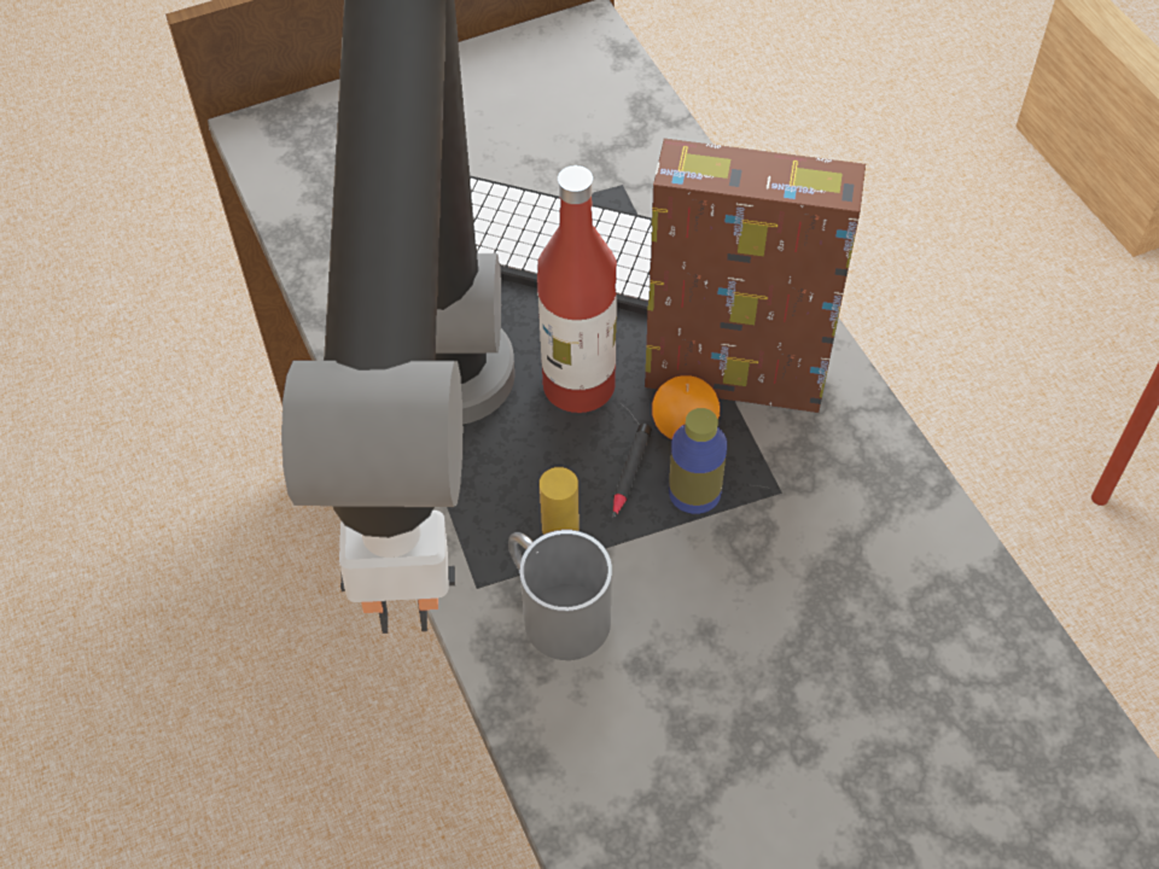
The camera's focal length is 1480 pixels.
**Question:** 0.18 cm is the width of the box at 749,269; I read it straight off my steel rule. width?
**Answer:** Roughly 0.18 meters. The 0.18 cm figure must have the wrong number or unit.

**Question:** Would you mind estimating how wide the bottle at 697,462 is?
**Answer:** 0.05 meters.

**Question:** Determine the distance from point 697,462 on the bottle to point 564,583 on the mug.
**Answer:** 0.17 meters.

